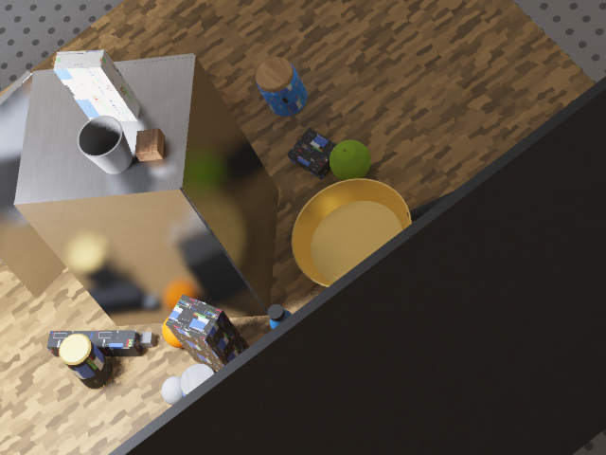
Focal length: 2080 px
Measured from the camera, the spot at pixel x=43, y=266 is 4.16 m away.
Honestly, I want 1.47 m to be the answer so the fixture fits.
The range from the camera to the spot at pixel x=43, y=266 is 4.16 m.
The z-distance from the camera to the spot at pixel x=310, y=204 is 4.07 m.
